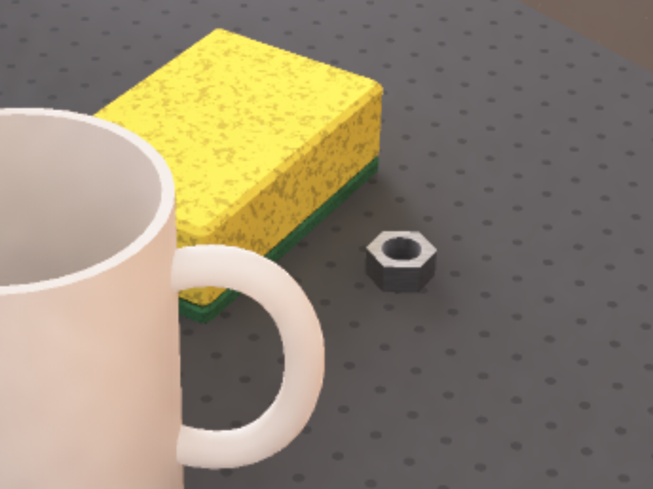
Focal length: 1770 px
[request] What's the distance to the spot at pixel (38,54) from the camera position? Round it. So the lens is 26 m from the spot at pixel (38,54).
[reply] It looks closer to 26 inches, so I'd double-check that 26 m.
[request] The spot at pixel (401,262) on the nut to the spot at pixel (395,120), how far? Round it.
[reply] 4 inches
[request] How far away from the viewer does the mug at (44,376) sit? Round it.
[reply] The mug at (44,376) sits about 16 inches away.
